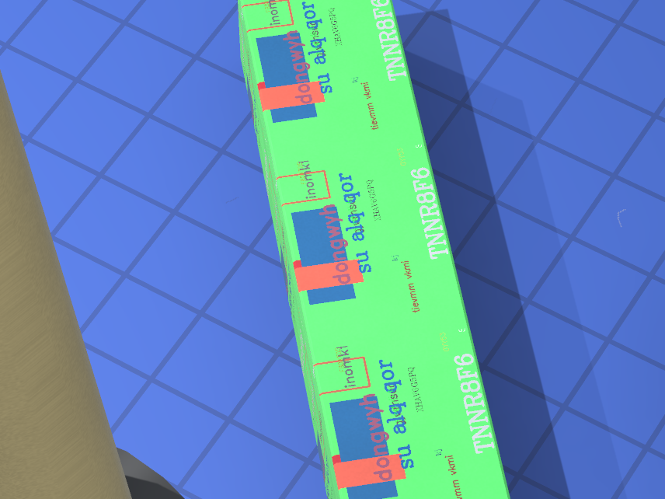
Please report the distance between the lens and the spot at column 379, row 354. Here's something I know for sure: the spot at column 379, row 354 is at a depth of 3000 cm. About 85.2 cm, going by the photo. Is 3000 cm a typo?
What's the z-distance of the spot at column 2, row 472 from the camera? 66.1 cm
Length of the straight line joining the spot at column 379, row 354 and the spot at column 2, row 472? 21 cm
